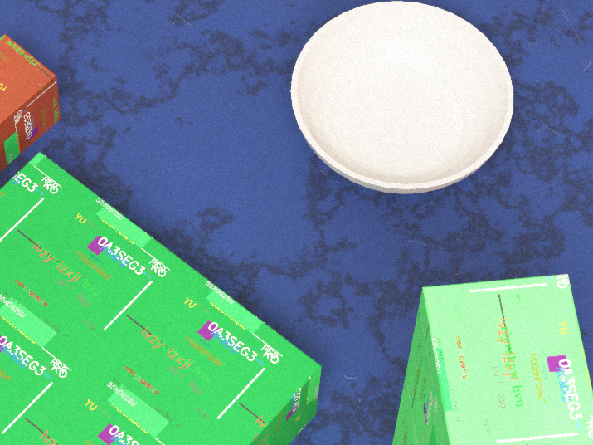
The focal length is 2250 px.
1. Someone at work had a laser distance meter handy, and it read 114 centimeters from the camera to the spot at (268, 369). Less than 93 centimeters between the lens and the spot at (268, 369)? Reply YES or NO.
NO
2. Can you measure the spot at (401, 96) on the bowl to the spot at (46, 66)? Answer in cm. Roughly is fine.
21 centimeters
